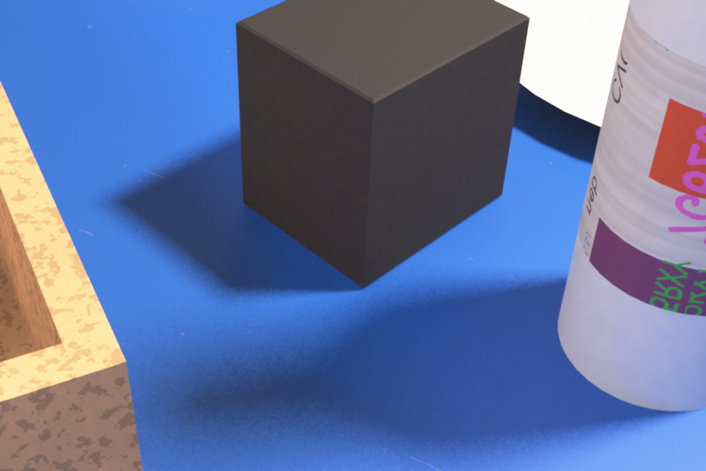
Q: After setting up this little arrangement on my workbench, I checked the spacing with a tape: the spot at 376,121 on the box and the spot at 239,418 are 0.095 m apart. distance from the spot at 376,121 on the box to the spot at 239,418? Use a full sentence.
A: The Euclidean distance from the spot at 376,121 on the box to the spot at 239,418 measures 0.095 m.
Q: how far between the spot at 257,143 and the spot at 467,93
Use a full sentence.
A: The 3D distance between the spot at 257,143 and the spot at 467,93 comes to 0.072 m.
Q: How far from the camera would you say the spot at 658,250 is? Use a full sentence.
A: The distance between the lens and the spot at 658,250 is 0.287 m.
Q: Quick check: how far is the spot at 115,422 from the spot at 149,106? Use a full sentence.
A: Measured in 3D, the distance from the spot at 115,422 to the spot at 149,106 is 0.216 m.
